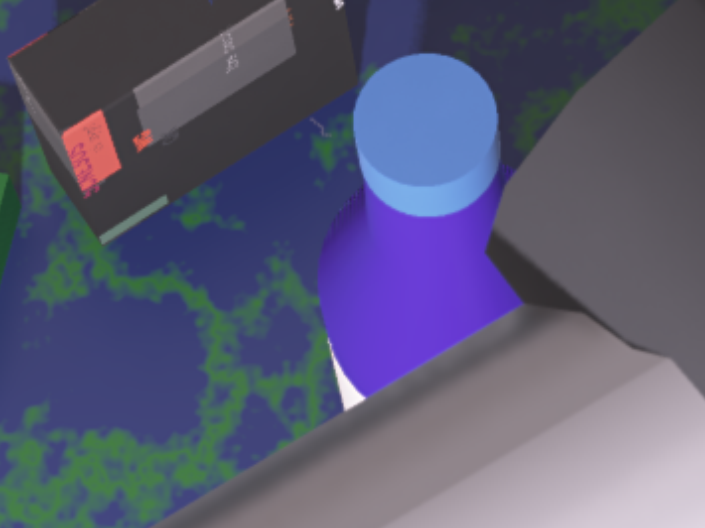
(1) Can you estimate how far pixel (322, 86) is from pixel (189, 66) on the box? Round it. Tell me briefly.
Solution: 0.07 metres
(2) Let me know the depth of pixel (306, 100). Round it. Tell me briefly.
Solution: Looks like 1.08 metres.
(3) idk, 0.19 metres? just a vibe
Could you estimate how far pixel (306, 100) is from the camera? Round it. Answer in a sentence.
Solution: The camera is 1.08 metres from pixel (306, 100).
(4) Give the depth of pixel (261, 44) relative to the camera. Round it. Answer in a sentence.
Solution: Its depth is about 1.03 metres.
